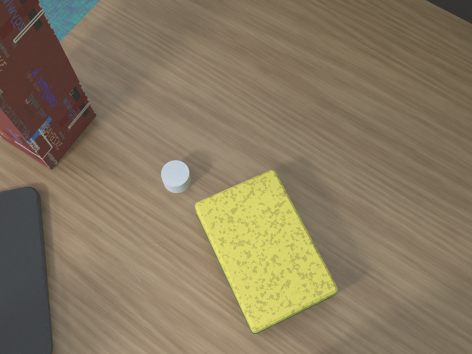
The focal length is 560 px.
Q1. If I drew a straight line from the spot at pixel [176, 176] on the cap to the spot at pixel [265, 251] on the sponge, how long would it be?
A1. 10 cm

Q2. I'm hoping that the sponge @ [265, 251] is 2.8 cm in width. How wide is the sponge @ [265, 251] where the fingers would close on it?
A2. 7.5 cm

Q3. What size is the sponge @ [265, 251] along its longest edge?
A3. 11.4 cm

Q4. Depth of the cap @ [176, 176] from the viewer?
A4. 47.8 cm

